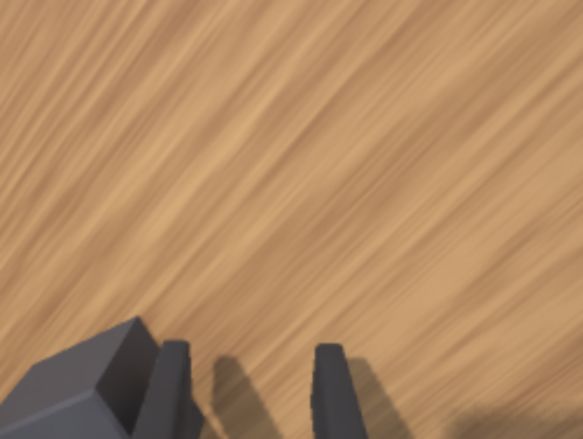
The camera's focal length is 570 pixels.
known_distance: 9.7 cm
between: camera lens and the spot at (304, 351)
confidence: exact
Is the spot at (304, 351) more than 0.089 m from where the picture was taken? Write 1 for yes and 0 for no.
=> 1
